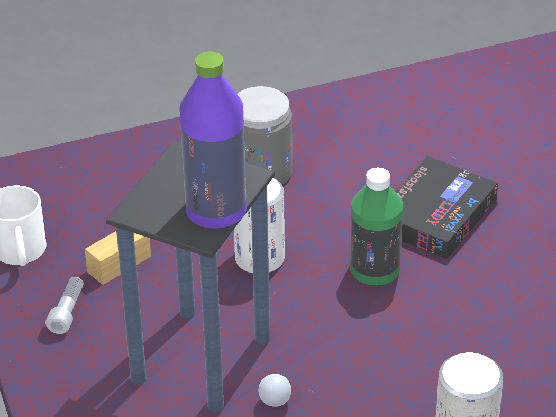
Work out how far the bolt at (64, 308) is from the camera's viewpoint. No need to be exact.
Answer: 2.2 m.
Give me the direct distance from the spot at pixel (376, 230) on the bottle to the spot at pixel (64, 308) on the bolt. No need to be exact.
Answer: 0.4 m.
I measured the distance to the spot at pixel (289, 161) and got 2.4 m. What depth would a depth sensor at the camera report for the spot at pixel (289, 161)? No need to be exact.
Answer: 2.4 m.
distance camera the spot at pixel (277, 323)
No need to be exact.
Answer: 2.2 m.
